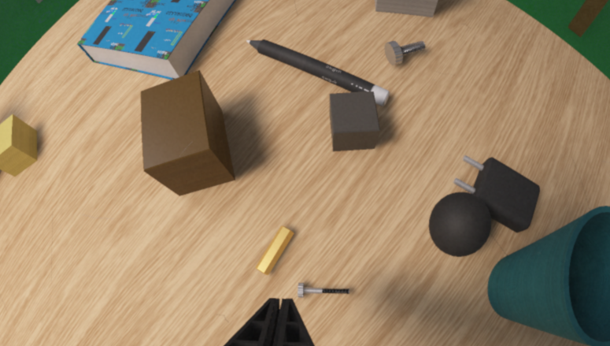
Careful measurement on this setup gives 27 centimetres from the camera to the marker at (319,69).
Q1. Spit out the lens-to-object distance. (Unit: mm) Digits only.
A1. 270

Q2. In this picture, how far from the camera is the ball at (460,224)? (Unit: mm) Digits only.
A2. 190

